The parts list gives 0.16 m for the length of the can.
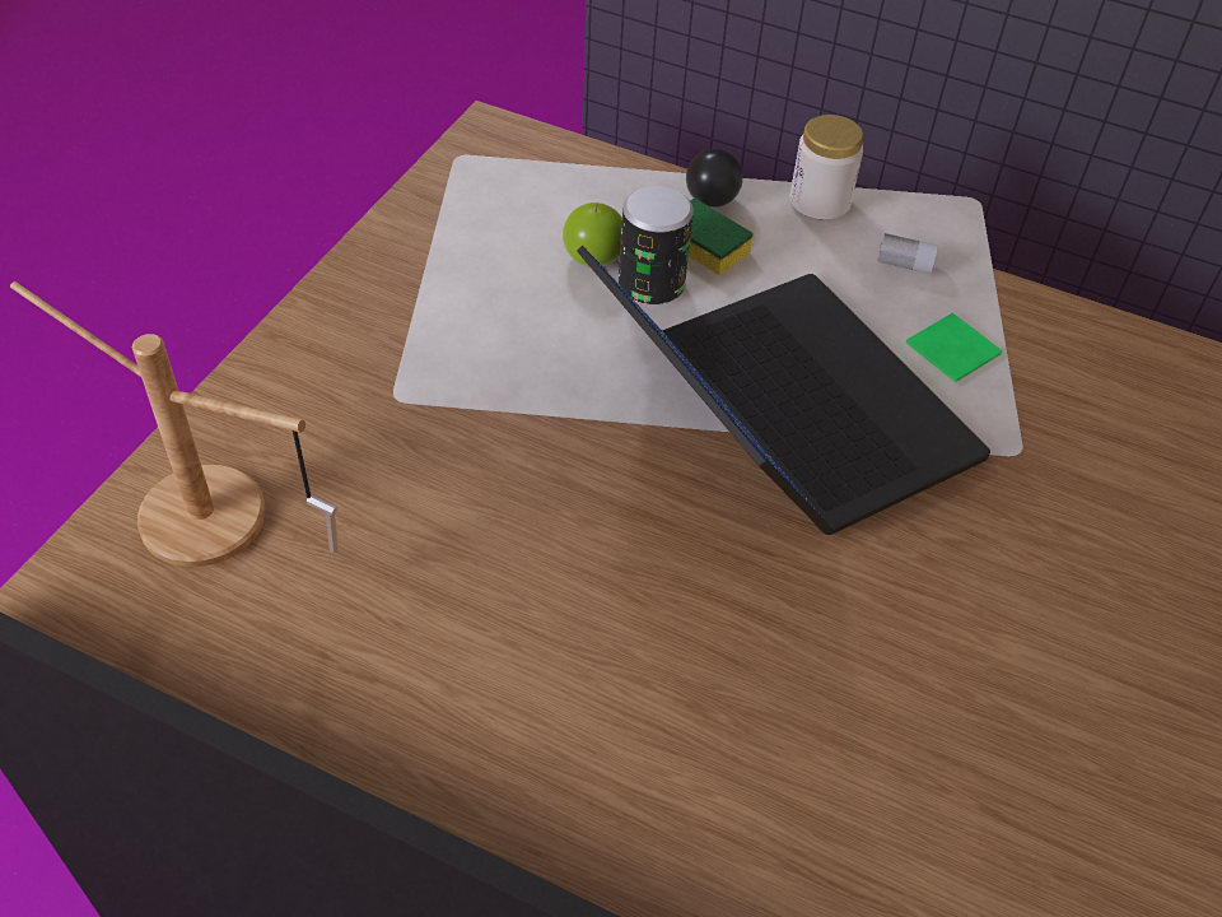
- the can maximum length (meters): 0.16
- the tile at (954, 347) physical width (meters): 0.09
